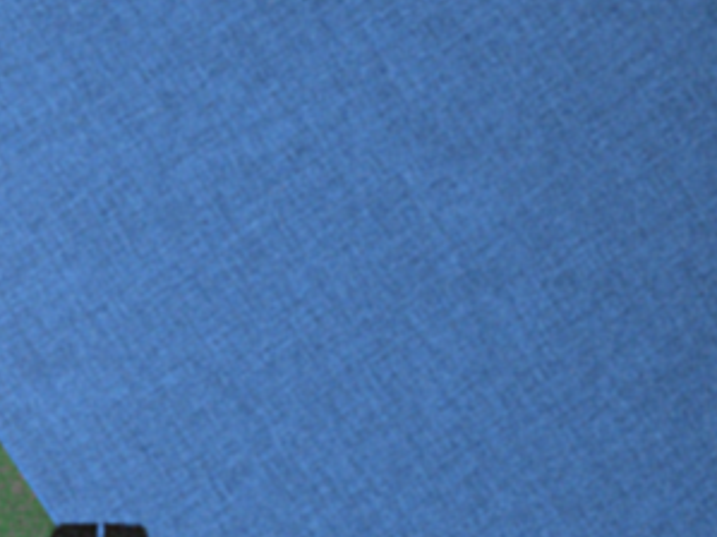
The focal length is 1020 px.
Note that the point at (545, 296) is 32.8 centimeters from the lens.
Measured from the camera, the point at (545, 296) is 32.8 centimeters away.
